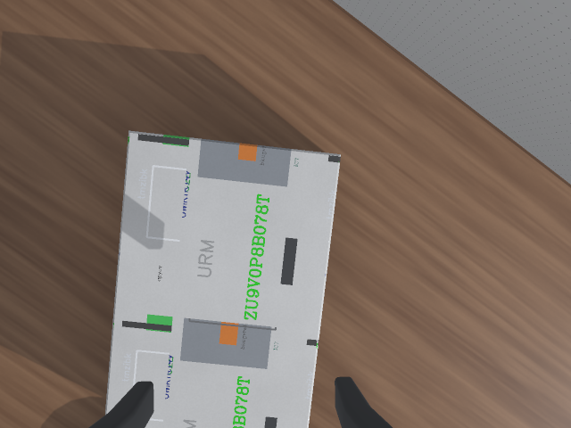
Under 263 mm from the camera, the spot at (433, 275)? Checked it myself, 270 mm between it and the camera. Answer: No
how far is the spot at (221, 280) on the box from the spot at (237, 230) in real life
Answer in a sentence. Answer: I get 23 mm.
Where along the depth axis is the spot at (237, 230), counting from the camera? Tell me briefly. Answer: Depth: 224 mm.
